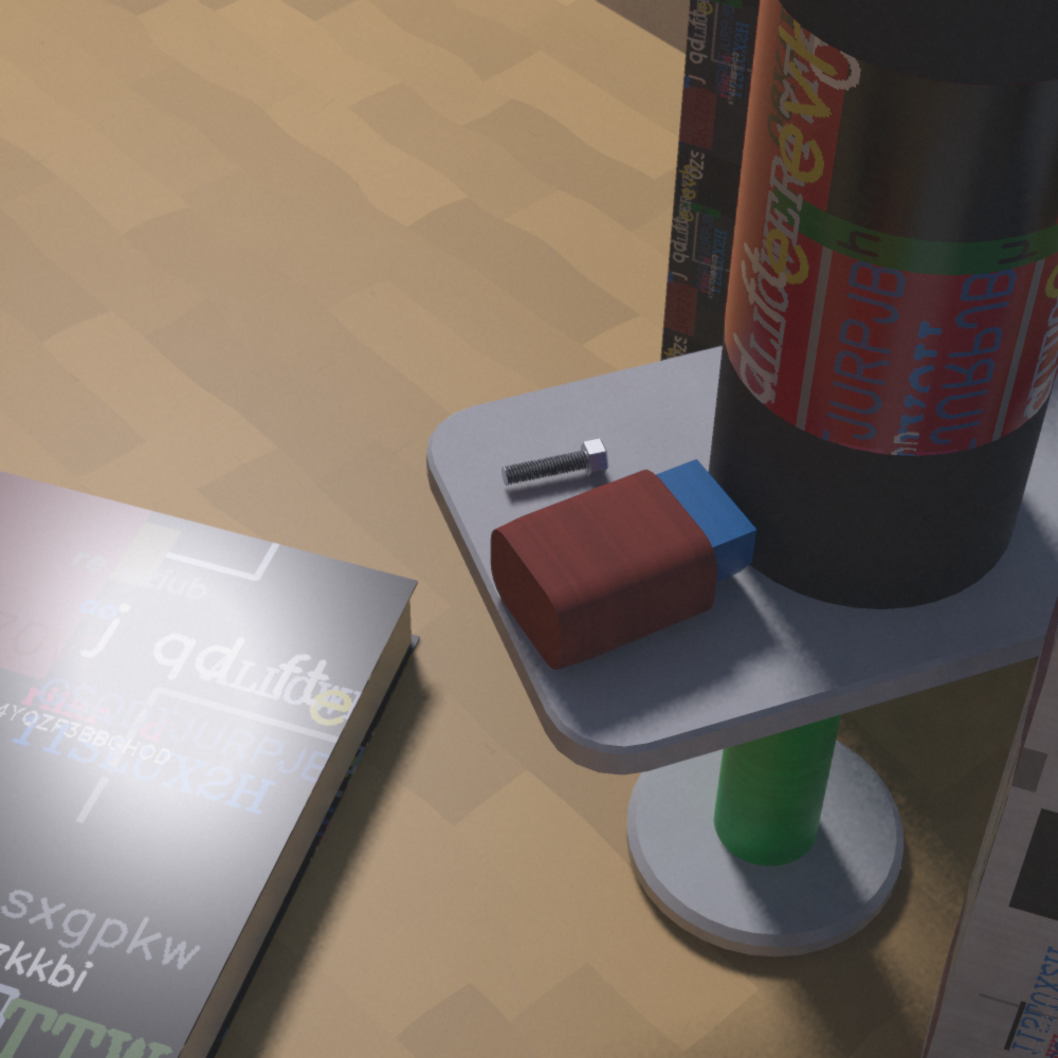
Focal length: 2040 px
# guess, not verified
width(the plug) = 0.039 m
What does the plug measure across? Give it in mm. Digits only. 28
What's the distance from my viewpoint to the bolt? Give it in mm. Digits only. 397
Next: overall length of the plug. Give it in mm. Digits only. 46
